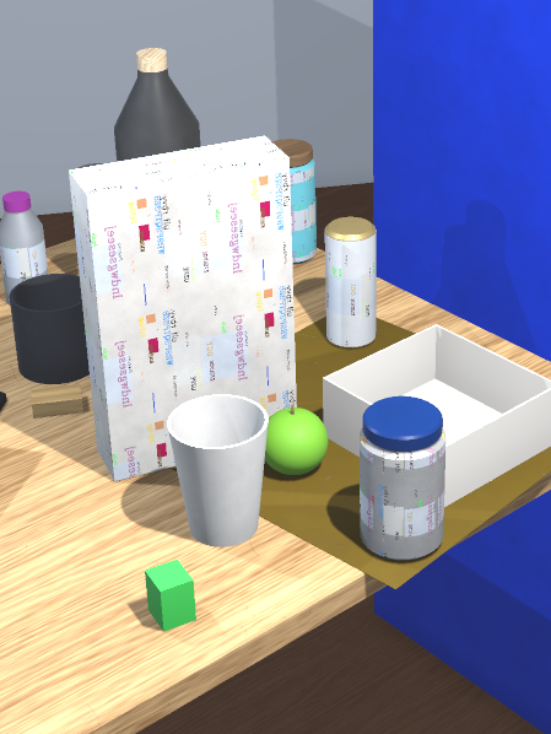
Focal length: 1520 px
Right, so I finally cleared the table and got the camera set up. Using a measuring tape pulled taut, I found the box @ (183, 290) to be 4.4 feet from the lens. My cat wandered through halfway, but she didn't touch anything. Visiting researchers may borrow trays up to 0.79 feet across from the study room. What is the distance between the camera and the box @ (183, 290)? 4.4 feet
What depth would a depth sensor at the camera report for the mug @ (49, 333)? 5 feet
